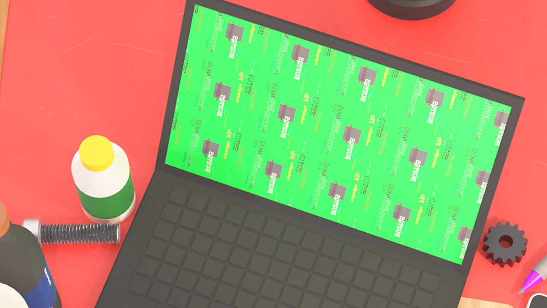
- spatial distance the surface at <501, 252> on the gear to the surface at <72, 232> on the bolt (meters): 0.4
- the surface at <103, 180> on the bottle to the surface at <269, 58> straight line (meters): 0.18
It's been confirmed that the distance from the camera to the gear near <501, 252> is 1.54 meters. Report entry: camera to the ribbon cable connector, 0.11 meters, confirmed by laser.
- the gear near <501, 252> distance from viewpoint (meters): 1.54
